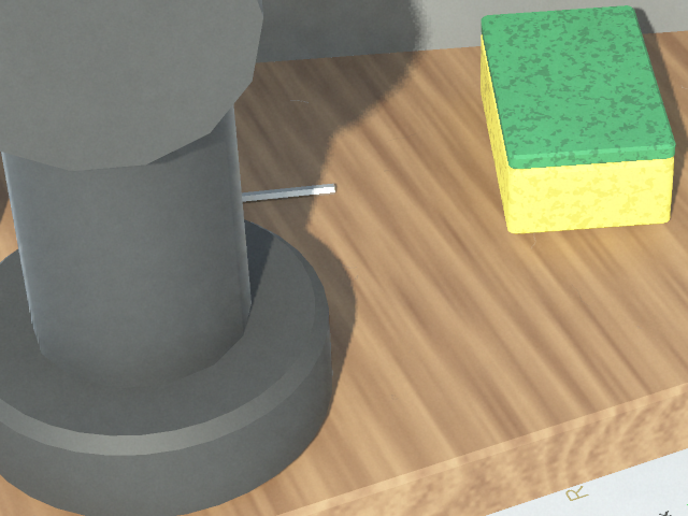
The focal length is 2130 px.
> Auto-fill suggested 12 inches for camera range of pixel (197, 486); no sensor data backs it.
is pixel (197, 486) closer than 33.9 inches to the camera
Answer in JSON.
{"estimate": true}
